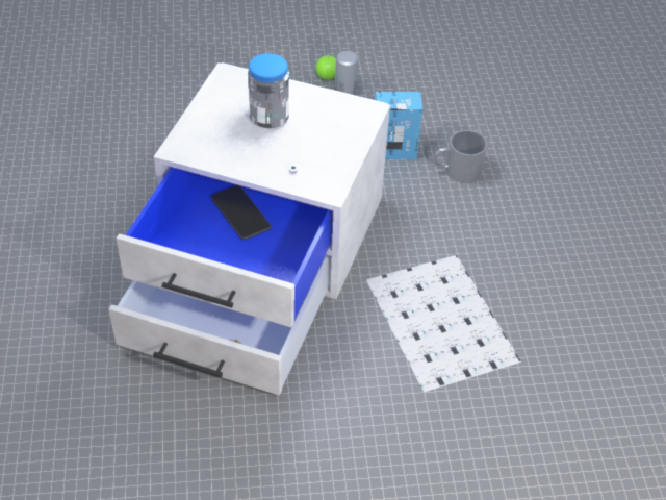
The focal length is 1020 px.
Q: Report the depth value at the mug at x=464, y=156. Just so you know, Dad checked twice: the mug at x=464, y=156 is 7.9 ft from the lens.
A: 7.9 ft from the camera.
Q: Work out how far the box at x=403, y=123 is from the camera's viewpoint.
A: 8 ft.
